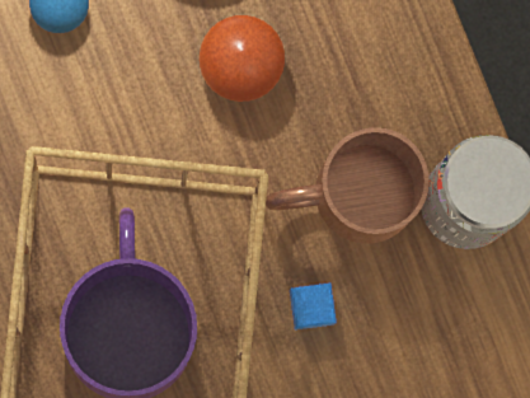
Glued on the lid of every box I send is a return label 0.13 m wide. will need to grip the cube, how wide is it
~0.03 m
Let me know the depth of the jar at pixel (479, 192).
~2 m
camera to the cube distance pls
~2.11 m
